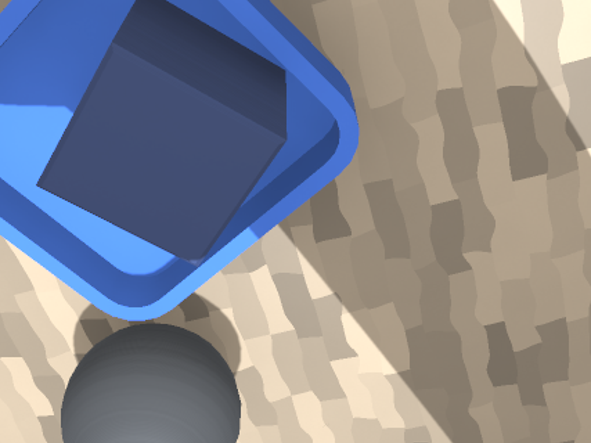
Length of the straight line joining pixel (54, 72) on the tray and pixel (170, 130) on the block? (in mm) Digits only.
60
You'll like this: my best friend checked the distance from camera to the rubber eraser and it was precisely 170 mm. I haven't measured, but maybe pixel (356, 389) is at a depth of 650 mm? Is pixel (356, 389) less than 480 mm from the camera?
Yep
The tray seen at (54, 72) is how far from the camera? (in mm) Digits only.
209
